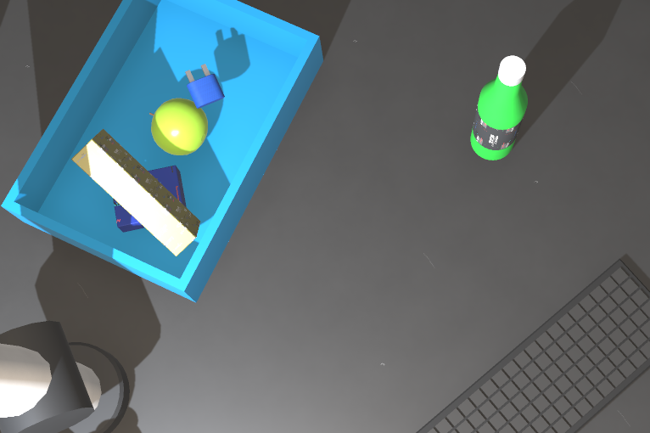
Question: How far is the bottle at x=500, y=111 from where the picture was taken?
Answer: 113.9 cm

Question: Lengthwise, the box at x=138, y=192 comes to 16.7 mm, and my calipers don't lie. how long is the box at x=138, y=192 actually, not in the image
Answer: About 16.7 cm, going by the photo. Is 16.7 mm a typo?

